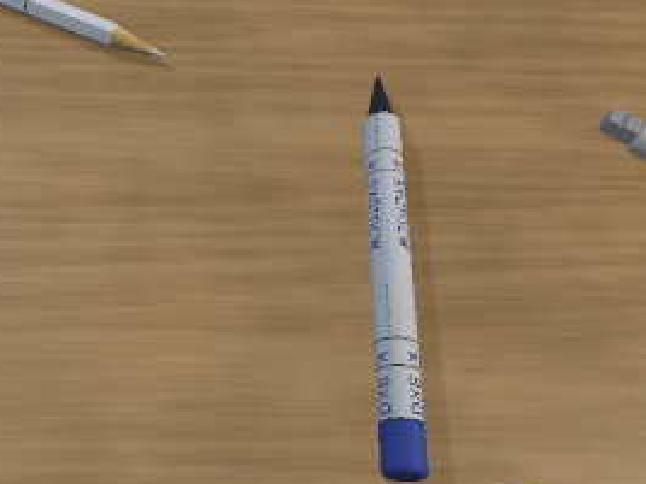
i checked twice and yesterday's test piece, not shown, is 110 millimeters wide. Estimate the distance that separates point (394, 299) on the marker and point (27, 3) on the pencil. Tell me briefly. Looks like 173 millimeters.
